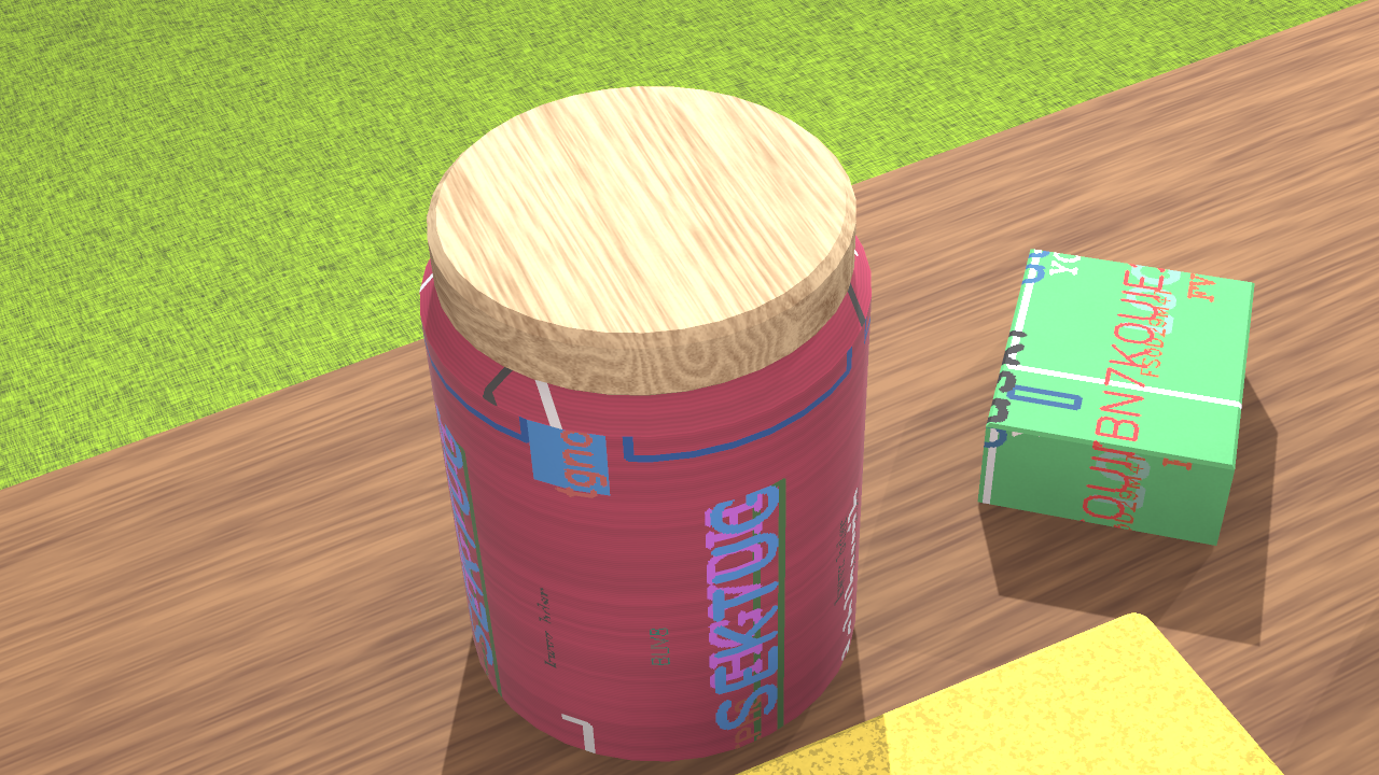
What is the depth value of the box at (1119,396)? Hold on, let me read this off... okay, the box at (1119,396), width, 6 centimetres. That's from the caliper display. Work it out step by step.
Actual size ~ 6.0 cm, as given
Endpoints: (1000, 371), (1240, 415)
Apparent size = sqrt((1240 - 1000)**2 + (415 - 371)**2) = 244 px
Focal length ~ 1860 px
Distance = focal length * actual size / apparent size = 1860 * 6.0 / 244 = 45.7 cm
